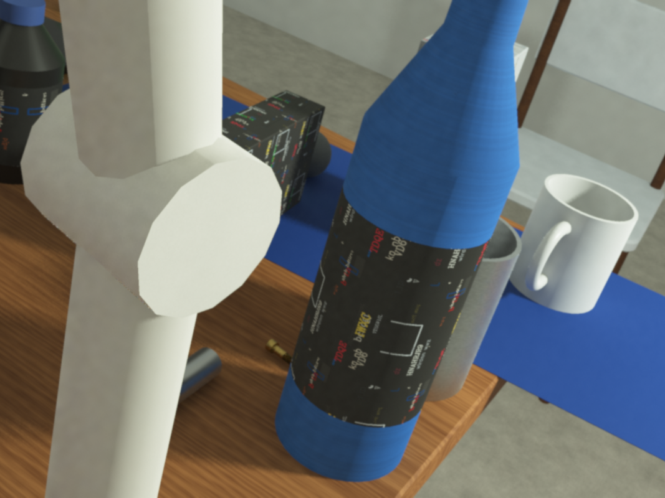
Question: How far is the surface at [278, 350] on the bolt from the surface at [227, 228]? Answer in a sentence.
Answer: Between the surface at [278, 350] on the bolt and the surface at [227, 228], the distance is 11.3 inches.

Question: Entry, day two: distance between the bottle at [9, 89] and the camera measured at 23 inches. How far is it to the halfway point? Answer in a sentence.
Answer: That would be 11.5 inches.

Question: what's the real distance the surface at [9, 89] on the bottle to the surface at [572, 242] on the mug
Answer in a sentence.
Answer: The Euclidean distance from the surface at [9, 89] on the bottle to the surface at [572, 242] on the mug measures 16.3 inches.

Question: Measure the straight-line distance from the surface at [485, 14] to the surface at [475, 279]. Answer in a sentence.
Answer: A string stretched from the surface at [485, 14] to the surface at [475, 279] would measure 6.9 inches.

